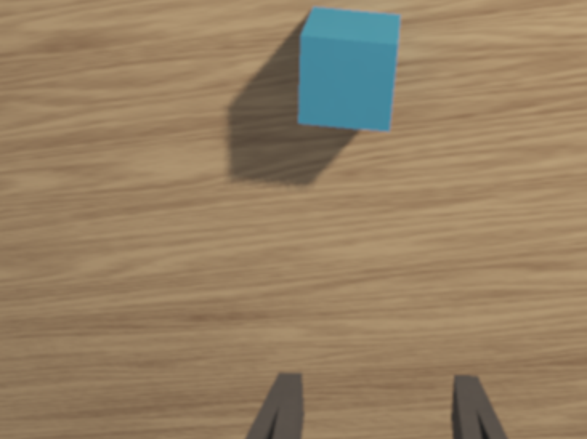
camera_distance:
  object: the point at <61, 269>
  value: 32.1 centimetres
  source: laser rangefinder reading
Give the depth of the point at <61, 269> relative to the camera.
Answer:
32.1 centimetres
